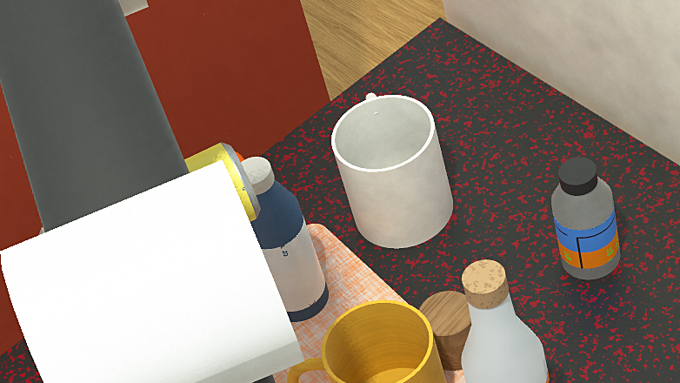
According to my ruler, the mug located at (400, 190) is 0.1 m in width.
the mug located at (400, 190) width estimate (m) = 0.1
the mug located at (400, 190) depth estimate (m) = 1.7
